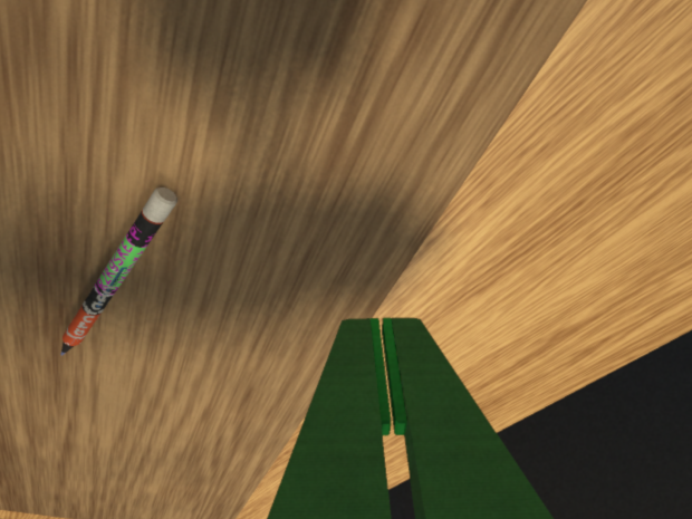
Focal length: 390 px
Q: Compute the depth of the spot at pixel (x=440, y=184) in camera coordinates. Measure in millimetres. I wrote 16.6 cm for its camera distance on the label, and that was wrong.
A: 162
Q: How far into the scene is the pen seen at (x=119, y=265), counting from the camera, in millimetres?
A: 173
